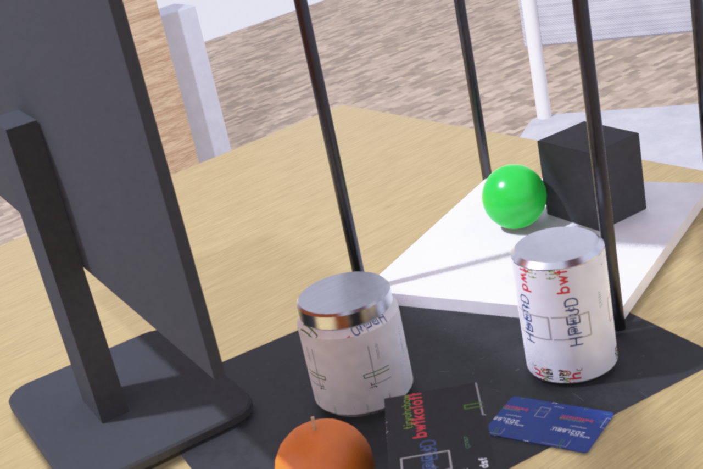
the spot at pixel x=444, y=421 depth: 29.8 inches
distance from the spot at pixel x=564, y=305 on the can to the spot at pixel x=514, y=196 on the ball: 10.9 inches
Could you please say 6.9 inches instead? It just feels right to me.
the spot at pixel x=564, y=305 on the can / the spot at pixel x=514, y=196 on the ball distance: 10.9 inches
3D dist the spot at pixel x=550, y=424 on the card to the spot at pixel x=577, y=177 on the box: 13.4 inches
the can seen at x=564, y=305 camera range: 34.2 inches
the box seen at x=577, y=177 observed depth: 44.1 inches
